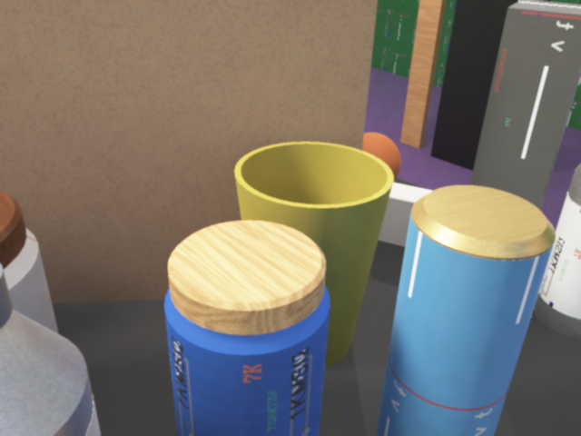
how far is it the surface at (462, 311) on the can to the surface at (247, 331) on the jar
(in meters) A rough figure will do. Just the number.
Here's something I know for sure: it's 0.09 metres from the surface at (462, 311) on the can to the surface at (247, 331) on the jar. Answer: 0.09
